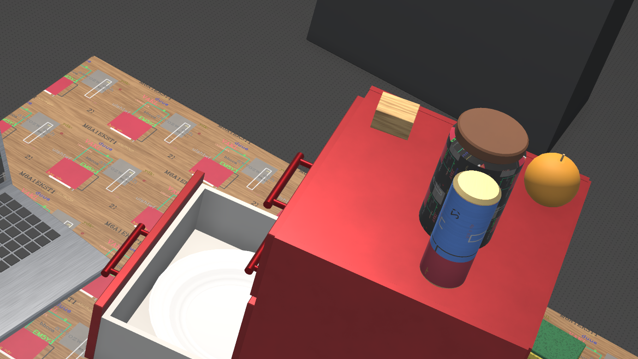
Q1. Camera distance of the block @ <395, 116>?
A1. I'd estimate 1.65 metres.

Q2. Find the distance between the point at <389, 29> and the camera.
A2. About 3.44 metres from the camera.

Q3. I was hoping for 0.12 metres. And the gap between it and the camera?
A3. The camera is 3.44 metres from the point at <389, 29>.

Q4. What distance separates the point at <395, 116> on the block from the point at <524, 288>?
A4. It's about 0.28 metres.

